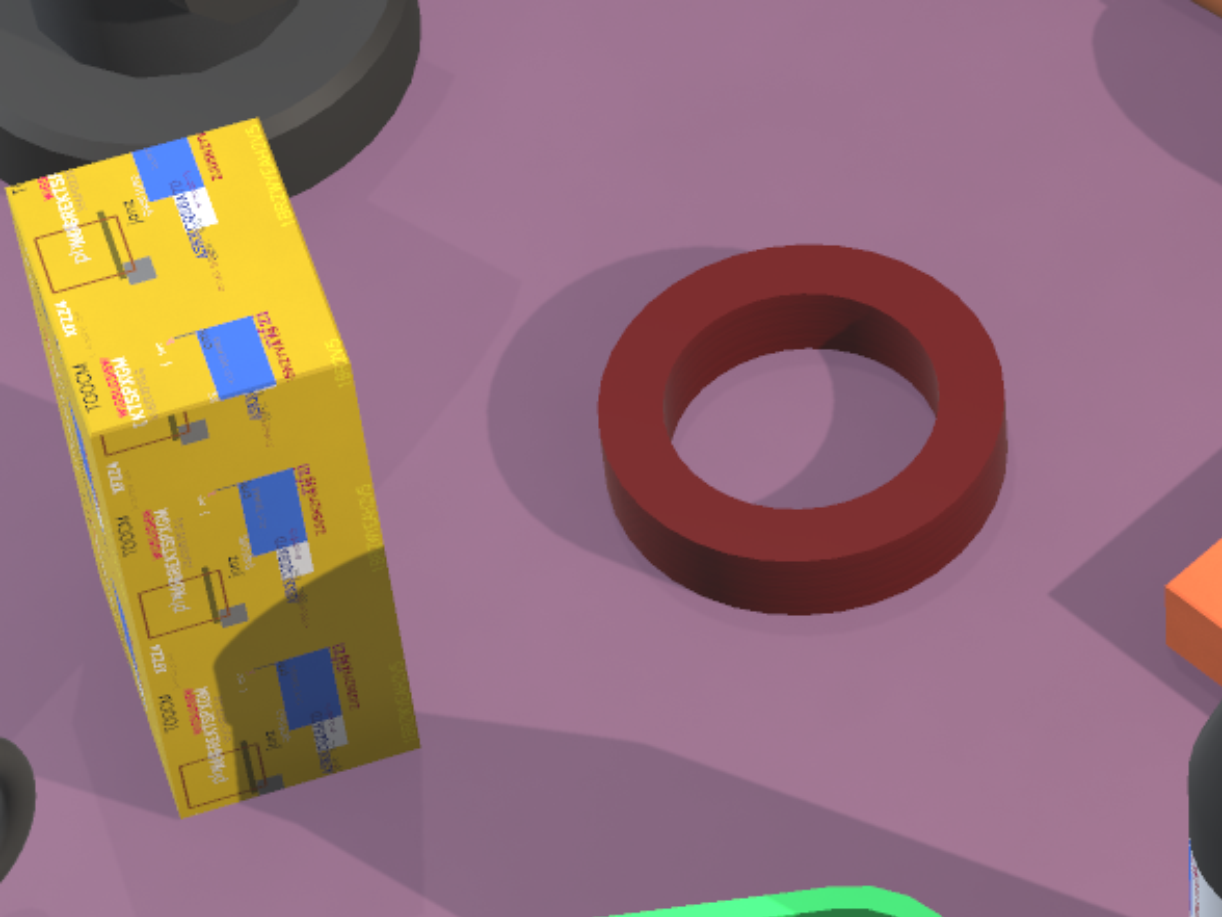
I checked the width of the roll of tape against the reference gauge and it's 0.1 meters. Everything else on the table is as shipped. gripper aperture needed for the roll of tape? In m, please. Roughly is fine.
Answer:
0.1 meters wide.
